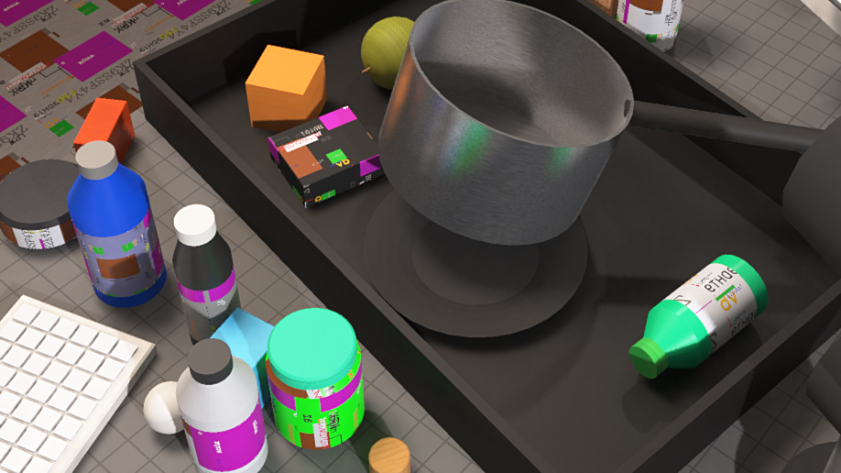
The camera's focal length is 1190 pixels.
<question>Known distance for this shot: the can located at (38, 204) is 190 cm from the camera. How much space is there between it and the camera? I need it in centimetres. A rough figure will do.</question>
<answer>190 cm.</answer>
